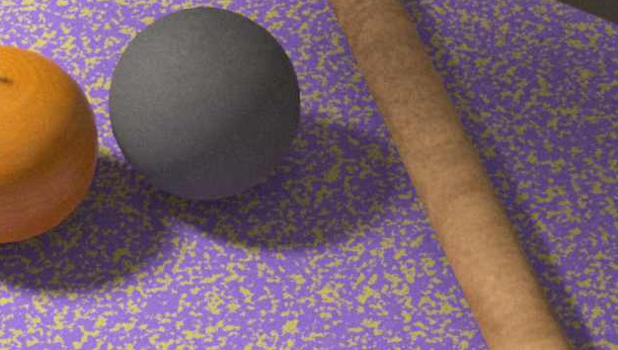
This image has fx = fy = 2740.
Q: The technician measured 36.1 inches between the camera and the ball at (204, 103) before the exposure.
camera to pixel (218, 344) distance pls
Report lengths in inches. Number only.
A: 36.1
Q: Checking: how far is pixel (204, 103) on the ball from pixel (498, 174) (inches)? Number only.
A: 4.6
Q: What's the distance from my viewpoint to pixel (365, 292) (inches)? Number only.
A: 36.7
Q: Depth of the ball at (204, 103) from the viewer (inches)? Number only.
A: 36.1
